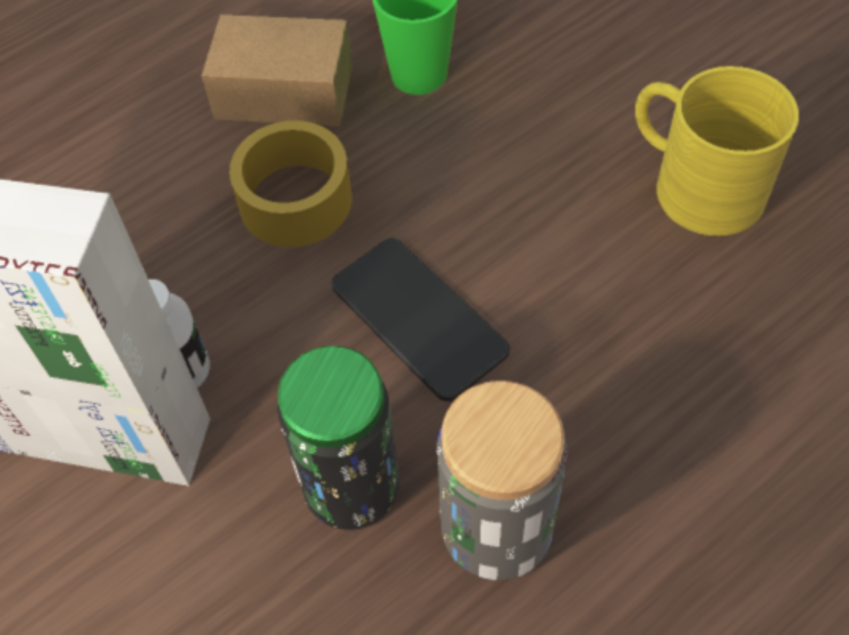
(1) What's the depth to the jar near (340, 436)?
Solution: It's about 62.6 cm away.
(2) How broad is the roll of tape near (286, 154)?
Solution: Probably around 9.2 cm.
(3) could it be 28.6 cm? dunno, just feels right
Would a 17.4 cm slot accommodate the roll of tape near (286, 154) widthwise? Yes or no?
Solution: yes
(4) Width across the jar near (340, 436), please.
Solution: Something like 6.5 cm.
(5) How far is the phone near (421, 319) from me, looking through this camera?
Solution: I'd say 82.8 cm.
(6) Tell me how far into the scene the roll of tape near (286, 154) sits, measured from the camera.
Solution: About 92.1 cm.
